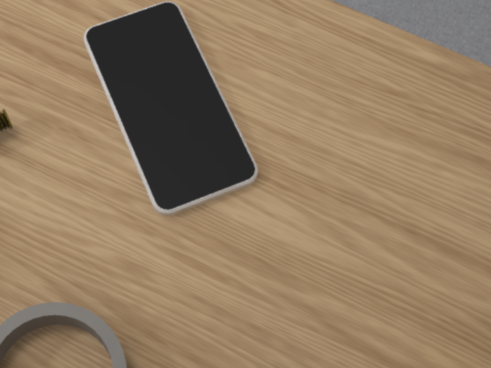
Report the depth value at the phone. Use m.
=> 0.681 metres.
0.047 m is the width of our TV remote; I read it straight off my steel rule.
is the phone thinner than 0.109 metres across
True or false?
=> True.
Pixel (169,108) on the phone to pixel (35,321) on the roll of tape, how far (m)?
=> 0.175 metres.
